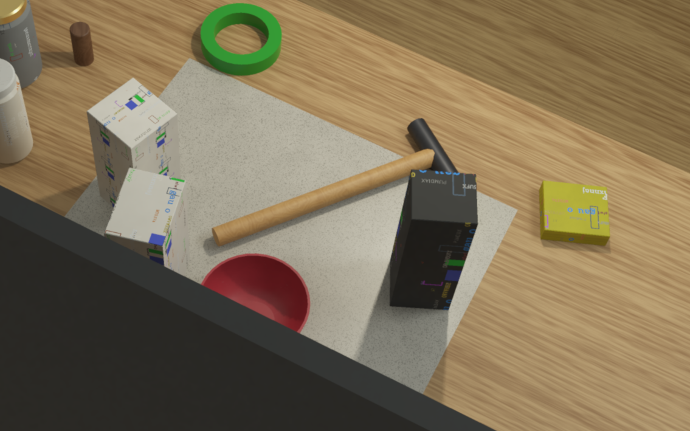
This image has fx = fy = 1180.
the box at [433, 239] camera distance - 131 cm.
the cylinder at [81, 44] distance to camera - 156 cm.
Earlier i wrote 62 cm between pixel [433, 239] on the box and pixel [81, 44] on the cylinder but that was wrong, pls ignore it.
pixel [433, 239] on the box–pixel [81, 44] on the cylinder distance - 57 cm.
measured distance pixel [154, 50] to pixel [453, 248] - 56 cm.
